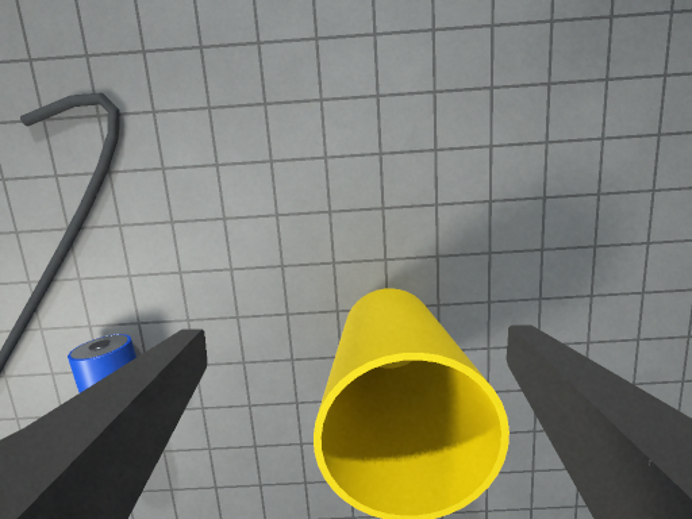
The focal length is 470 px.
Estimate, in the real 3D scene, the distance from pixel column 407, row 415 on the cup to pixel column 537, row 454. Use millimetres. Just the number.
118
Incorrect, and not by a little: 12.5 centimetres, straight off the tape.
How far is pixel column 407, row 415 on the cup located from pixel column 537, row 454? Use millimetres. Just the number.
125
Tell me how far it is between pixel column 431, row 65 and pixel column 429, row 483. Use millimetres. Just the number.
211
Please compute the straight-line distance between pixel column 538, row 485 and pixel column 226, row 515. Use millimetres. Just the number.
220
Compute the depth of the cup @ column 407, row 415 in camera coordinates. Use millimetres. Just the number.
258
